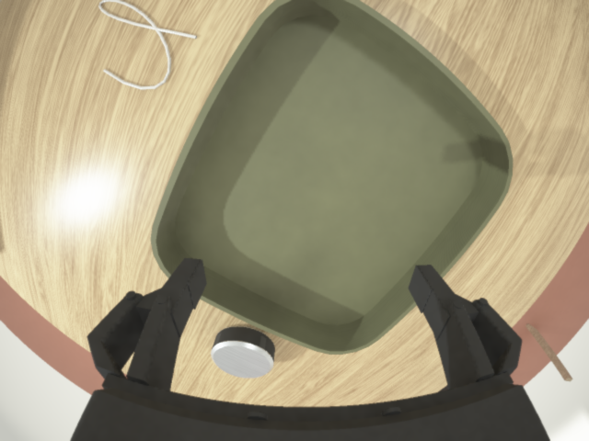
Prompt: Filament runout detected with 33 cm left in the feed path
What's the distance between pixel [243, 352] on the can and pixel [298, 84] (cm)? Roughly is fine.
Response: roughly 30 cm

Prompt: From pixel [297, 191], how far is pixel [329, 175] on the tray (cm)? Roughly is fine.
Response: roughly 3 cm

